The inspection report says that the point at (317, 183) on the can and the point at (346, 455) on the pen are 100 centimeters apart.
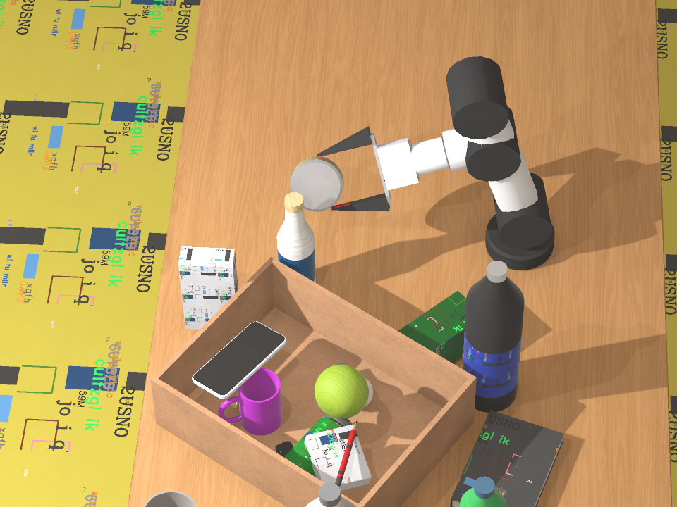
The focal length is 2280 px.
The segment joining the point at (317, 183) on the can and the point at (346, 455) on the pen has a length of 100 centimeters.
